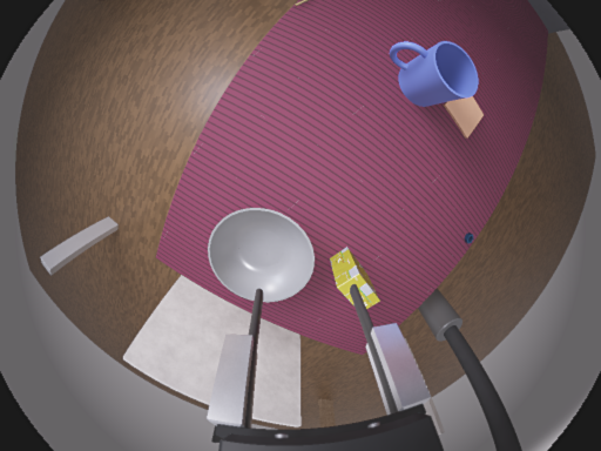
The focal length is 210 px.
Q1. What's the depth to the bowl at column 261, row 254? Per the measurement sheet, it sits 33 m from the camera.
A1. It looks closer to 33.2 cm, so I'd double-check that 33 m.

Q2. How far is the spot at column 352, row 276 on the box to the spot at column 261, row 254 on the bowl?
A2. 15.1 cm

